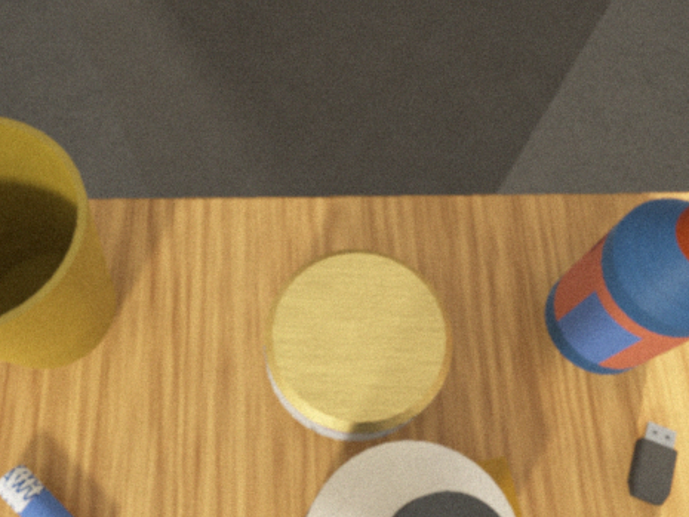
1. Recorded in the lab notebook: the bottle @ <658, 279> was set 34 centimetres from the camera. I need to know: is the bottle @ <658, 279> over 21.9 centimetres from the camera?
Yes.
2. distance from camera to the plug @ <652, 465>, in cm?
41.5 centimetres.
